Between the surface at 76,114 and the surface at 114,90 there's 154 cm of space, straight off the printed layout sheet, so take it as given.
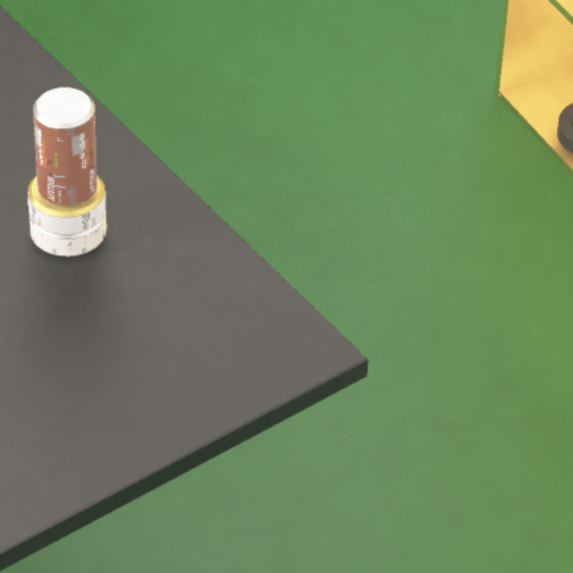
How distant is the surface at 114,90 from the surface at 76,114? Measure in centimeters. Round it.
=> 154 cm
